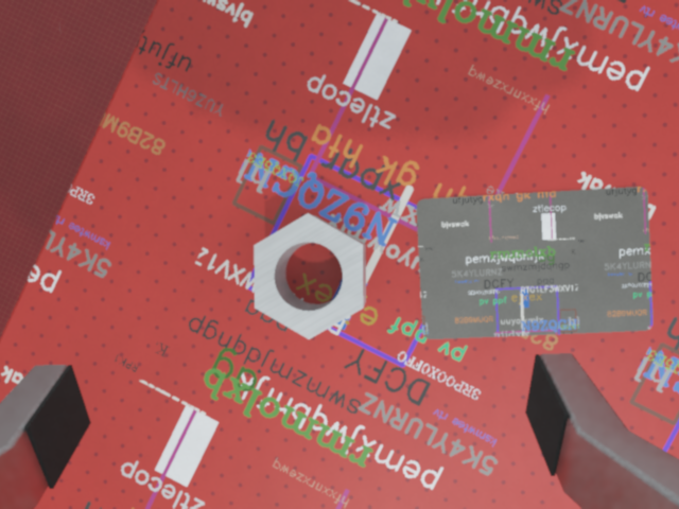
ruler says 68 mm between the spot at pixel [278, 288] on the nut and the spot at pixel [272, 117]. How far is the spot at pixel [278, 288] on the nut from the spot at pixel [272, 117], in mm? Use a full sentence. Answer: In the real scene, the spot at pixel [278, 288] on the nut and the spot at pixel [272, 117] are separated by 68 mm, point to point.
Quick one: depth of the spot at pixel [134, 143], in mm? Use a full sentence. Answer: The depth of the spot at pixel [134, 143] is 217 mm.
